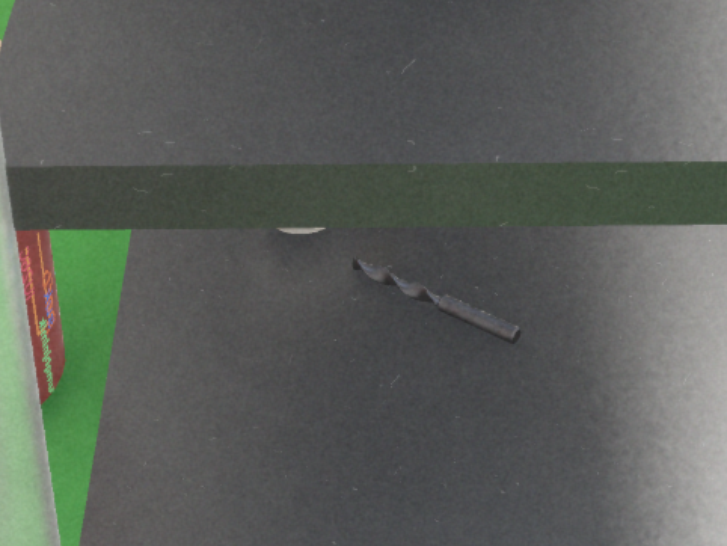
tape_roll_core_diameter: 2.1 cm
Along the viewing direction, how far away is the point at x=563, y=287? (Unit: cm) 52.4
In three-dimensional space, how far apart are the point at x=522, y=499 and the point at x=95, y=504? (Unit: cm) 10.6
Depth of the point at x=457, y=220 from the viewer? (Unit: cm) 32.2
